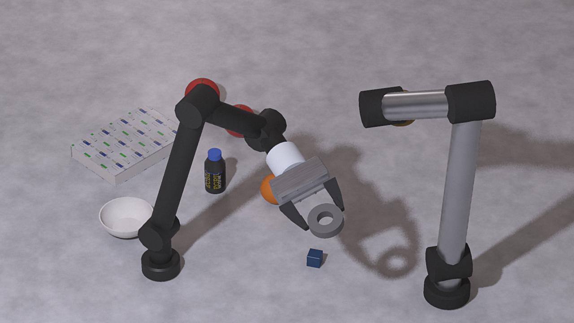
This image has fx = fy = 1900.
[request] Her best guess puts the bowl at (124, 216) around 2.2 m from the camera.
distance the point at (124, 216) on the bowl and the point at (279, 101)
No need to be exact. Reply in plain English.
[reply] That's roughly 0.5 m.
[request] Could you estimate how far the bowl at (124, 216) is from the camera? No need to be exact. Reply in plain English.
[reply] Maybe 4.1 m.
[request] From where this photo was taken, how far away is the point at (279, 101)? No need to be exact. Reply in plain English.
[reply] Roughly 4.4 m from the viewpoint.
